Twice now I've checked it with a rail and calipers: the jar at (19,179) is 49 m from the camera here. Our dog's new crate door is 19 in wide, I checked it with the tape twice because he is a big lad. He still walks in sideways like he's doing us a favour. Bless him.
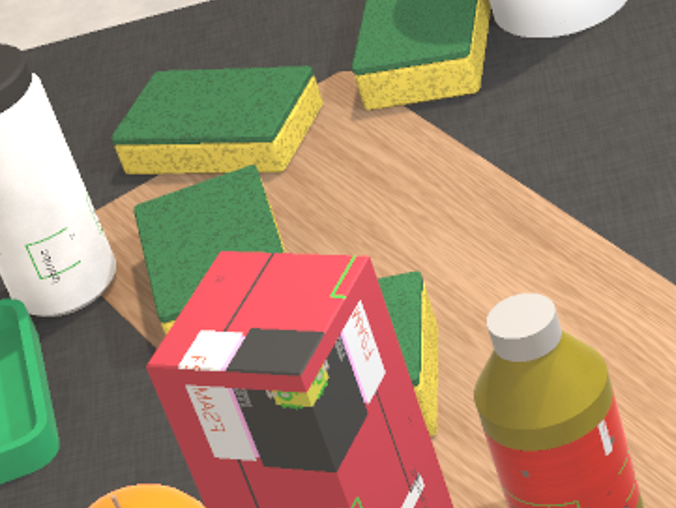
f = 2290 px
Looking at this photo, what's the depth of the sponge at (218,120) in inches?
Approximately 53.5 in.
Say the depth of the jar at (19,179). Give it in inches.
Roughly 48.6 in. The 49 m figure must have the wrong number or unit.
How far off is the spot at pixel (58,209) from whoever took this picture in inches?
Looks like 49.4 in.
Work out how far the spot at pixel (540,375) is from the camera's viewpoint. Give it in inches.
Somewhere near 38.3 in.
